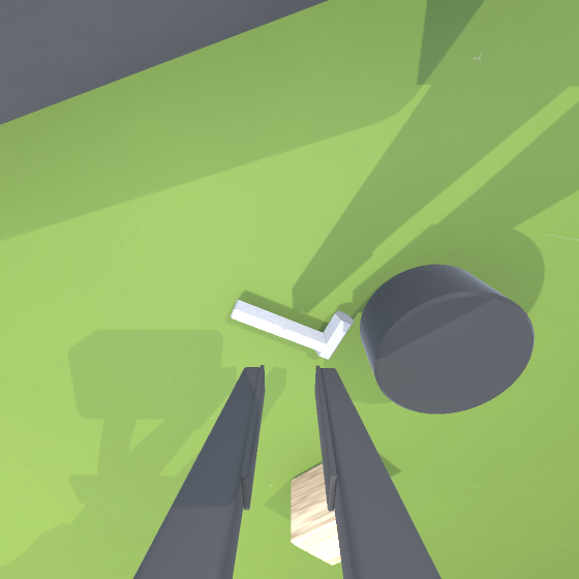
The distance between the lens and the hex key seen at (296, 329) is 10.9 centimetres.
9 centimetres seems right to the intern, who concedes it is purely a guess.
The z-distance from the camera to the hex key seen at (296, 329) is 10.9 centimetres.
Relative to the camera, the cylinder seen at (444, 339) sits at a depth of 8.7 centimetres.
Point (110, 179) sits 9.2 centimetres from the camera.
